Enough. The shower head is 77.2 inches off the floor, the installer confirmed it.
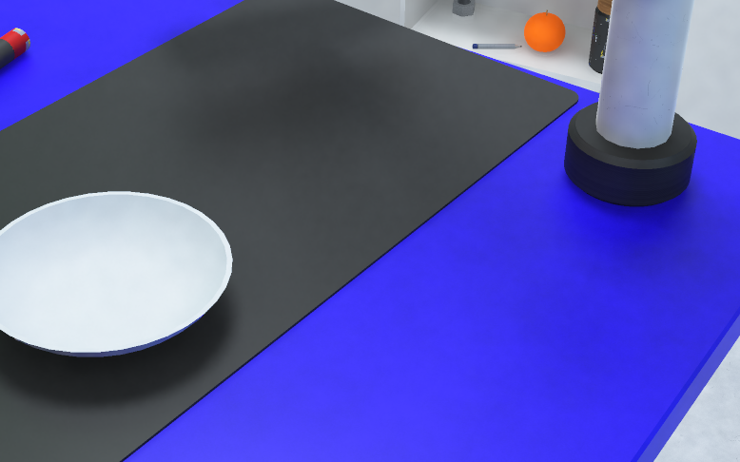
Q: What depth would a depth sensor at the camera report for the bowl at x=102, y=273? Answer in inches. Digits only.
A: 30.8
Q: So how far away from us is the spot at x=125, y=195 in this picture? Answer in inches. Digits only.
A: 31.7
